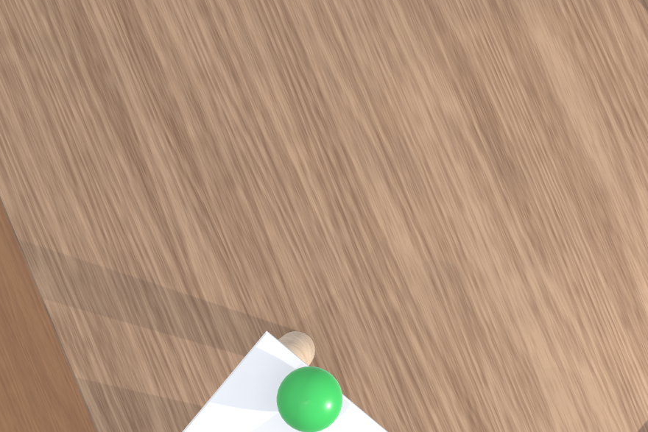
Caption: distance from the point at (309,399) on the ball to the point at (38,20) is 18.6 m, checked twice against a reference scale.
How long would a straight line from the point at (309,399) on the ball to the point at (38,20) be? That 18.6 m doesn't fit this picture. I'd estimate 18.6 inches.
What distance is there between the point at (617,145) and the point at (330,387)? 16.4 inches
